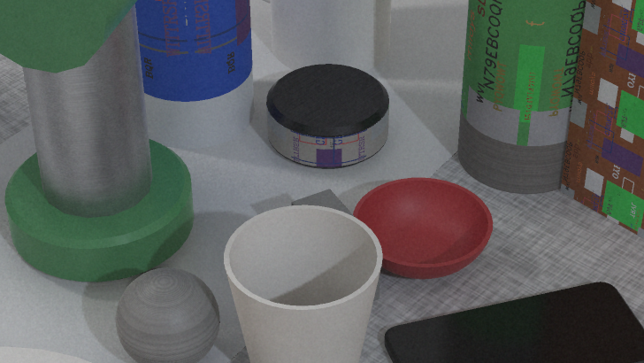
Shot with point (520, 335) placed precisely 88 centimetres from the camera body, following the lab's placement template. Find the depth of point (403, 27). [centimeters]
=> 118 centimetres
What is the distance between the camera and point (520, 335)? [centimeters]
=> 88 centimetres
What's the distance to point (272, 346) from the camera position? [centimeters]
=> 80.9 centimetres
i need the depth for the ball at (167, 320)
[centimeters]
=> 82.6 centimetres
